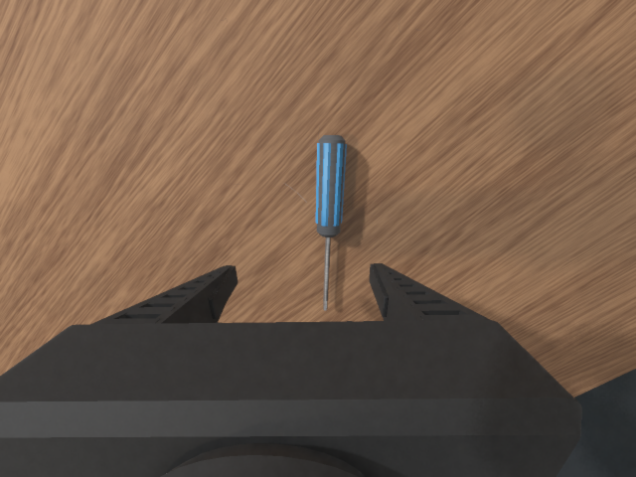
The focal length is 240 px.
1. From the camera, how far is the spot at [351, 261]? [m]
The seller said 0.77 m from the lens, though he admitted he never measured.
0.2
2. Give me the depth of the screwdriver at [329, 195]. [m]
0.162
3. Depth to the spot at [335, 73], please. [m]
0.152
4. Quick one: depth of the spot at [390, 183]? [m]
0.176
